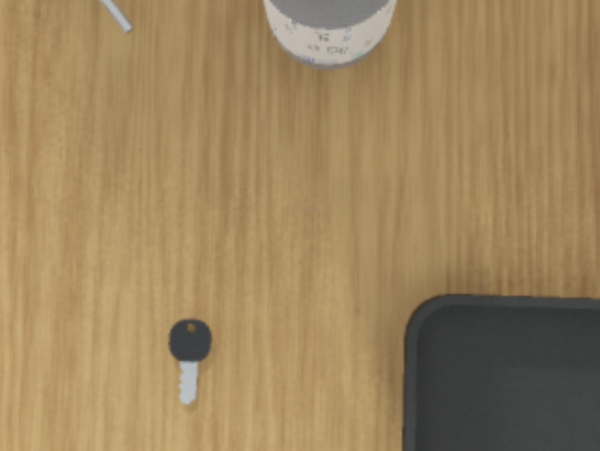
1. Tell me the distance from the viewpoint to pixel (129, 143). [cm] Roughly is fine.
I'd say 48 cm.
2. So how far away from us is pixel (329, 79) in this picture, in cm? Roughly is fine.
Approximately 48 cm.
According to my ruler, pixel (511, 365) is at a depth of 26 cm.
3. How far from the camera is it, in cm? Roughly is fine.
The depth is 26 cm.
